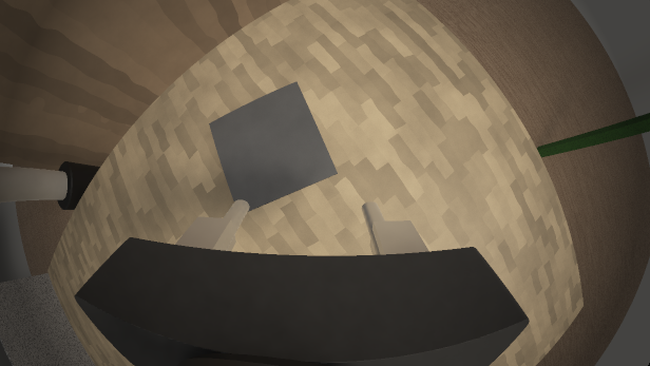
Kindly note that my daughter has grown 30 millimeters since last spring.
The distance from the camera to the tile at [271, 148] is 231 millimeters.
